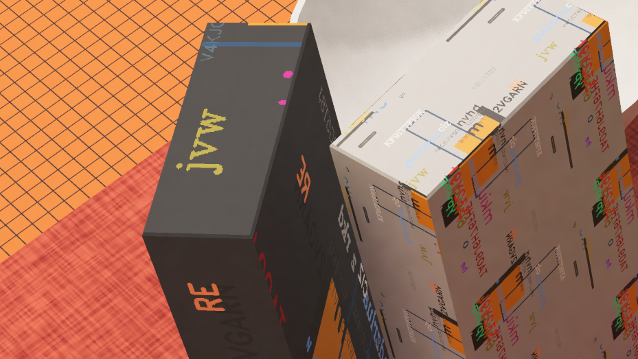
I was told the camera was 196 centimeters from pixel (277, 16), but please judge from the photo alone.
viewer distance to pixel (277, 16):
204.9 centimeters
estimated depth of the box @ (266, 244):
73.9 centimeters
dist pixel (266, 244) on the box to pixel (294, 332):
4.3 centimeters
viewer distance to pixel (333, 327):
81.4 centimeters
